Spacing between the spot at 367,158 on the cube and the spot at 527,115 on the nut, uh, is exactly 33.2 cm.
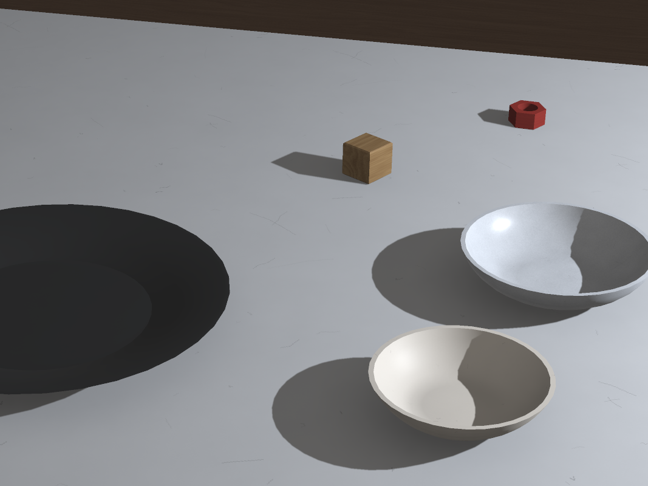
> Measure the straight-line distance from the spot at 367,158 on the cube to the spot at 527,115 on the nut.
33.2 cm.
